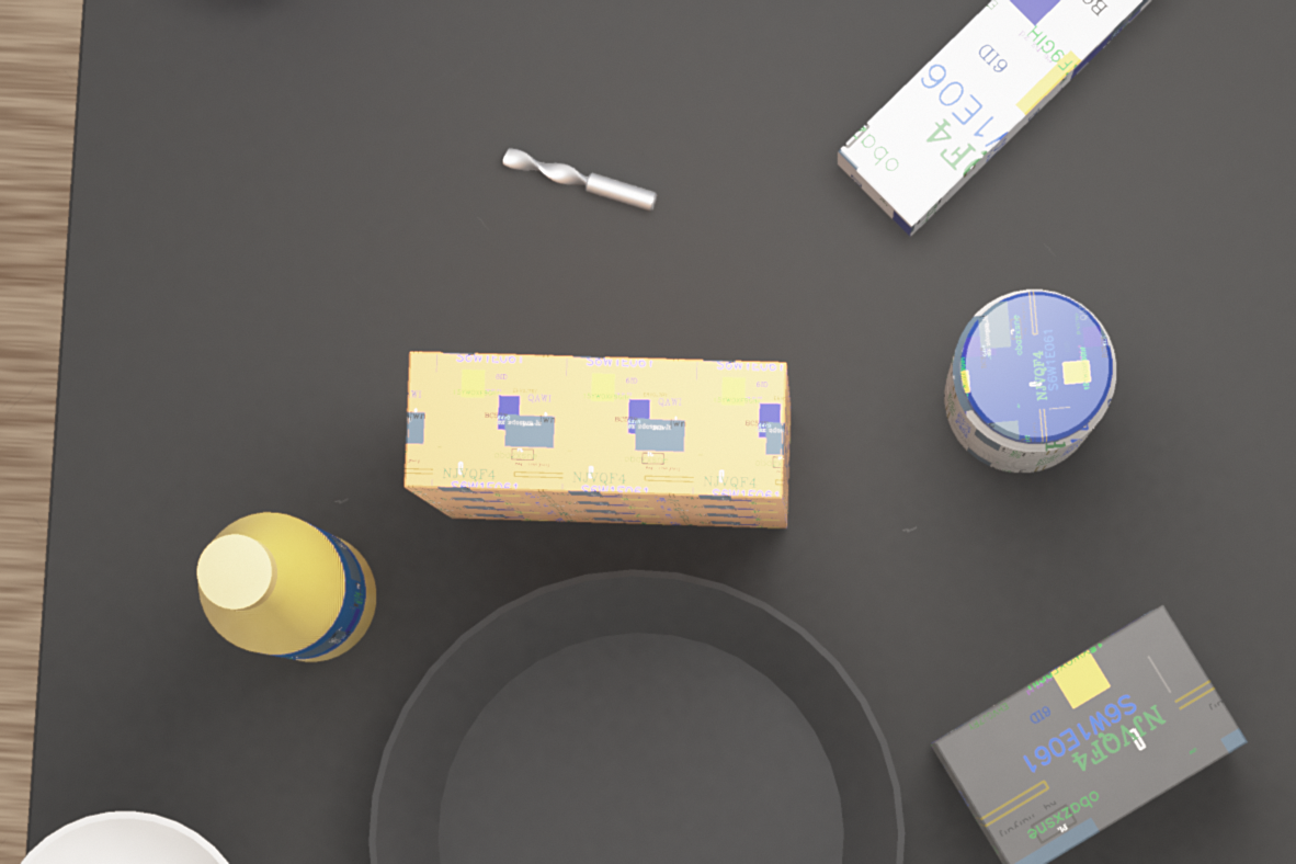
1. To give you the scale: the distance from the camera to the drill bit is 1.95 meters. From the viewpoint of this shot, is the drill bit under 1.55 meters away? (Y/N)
N
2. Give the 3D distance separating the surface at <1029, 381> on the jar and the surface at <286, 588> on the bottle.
approximately 0.36 meters
